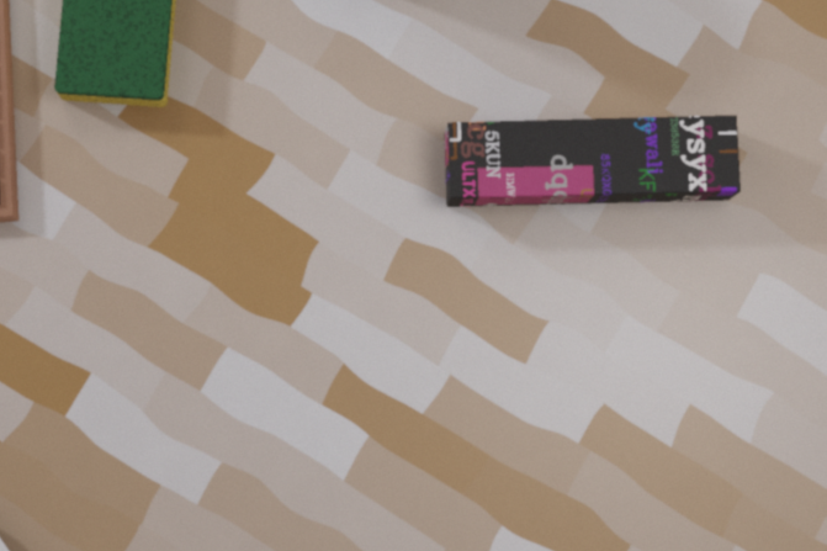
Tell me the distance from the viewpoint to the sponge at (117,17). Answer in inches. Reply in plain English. The sponge at (117,17) has a depth from the camera of 44.2 inches.
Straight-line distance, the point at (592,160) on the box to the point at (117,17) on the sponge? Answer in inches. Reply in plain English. Going straight from the point at (592,160) on the box to the point at (117,17) on the sponge covers 12.2 inches.
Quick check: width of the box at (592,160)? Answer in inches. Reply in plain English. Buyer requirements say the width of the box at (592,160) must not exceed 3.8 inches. The physical width of the box at (592,160) comes out to 2 inches.
